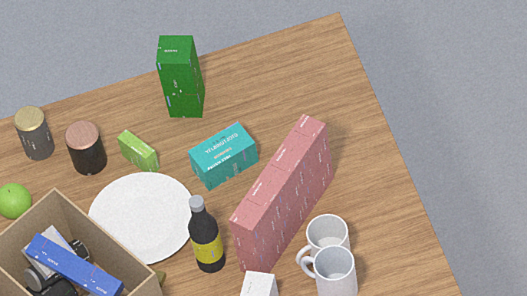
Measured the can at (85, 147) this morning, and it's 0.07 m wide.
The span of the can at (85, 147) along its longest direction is 0.12 m.
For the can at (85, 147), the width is 0.07 m.
